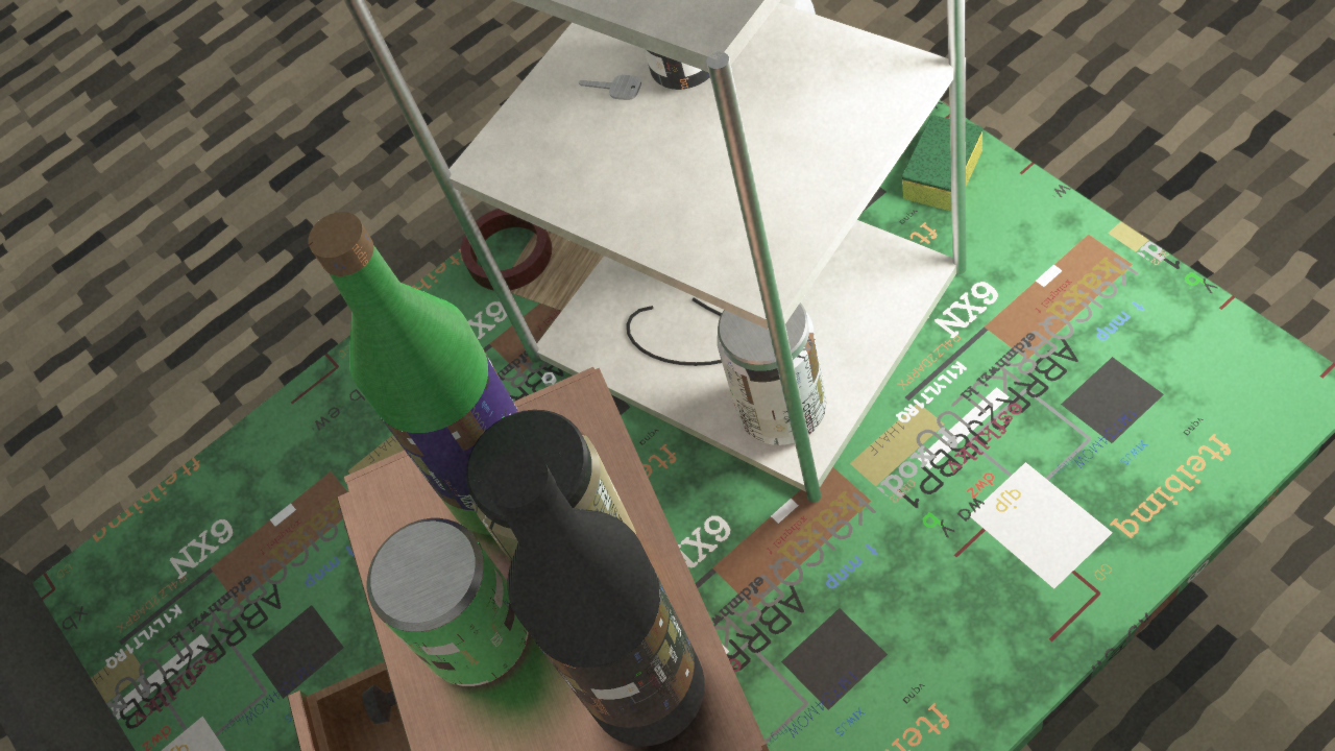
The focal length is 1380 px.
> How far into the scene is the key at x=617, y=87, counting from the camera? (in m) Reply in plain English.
In camera coordinates, the key at x=617, y=87 has a depth of 1.218 m.
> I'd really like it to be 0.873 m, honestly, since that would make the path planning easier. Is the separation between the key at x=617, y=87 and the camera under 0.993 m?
no
